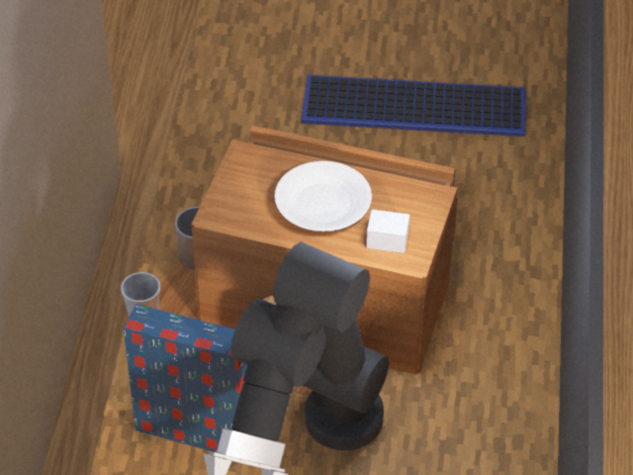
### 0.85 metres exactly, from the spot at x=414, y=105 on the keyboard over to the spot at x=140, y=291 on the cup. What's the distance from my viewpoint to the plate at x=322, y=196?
3.54 metres

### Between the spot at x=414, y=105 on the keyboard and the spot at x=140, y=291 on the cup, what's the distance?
0.85 metres

